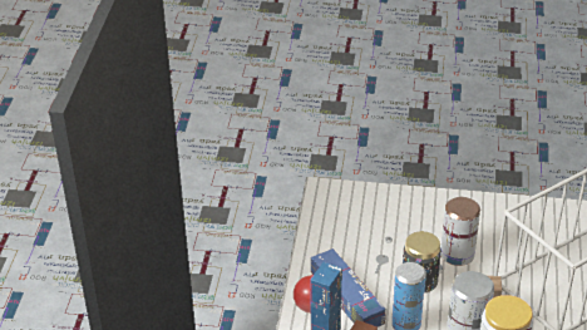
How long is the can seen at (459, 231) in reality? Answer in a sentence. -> Along its longest axis, the can seen at (459, 231) measures 0.4 ft.
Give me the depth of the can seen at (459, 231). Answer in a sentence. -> The camera is separated from the can seen at (459, 231) by 7.1 ft.
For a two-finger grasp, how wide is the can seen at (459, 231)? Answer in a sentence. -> The physical width of the can seen at (459, 231) comes out to 0.2 ft.
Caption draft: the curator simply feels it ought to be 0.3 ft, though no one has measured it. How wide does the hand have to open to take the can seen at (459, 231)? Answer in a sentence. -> Width-wise, the can seen at (459, 231) comes in at 0.2 ft.
